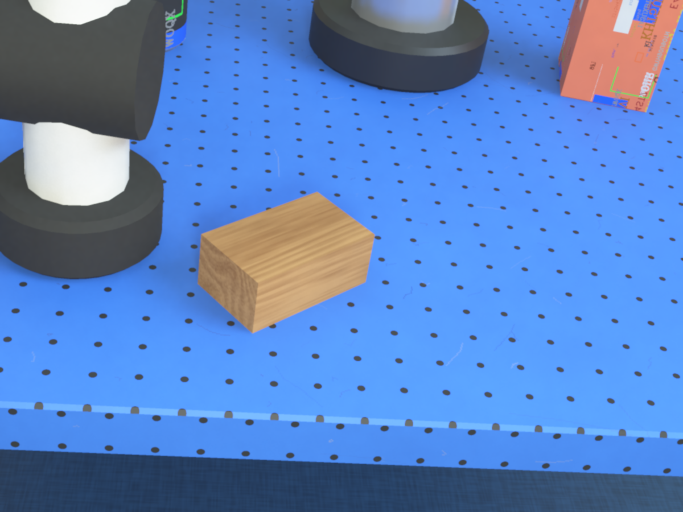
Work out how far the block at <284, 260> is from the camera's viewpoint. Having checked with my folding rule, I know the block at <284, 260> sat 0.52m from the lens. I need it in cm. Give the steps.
Distance = 52.0 cm, as given
There's nothing to calculate: the depth is 52.0 cm.
